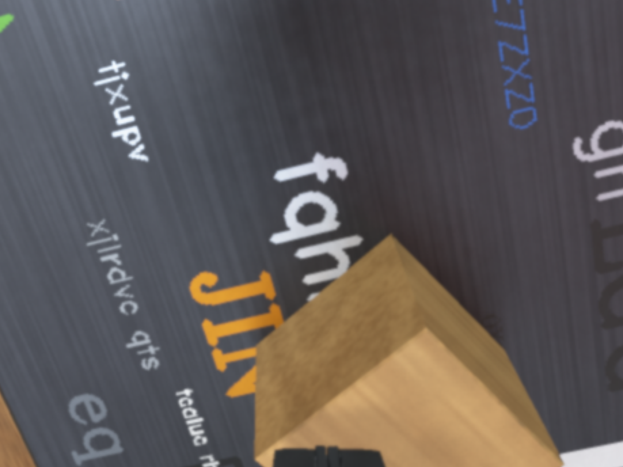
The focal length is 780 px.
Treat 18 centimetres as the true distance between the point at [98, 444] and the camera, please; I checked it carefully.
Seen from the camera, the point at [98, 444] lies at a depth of 18 centimetres.
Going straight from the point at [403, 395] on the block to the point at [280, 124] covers 5.6 centimetres.
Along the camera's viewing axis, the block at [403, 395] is 13.2 centimetres out.
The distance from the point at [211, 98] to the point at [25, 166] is 4 centimetres.
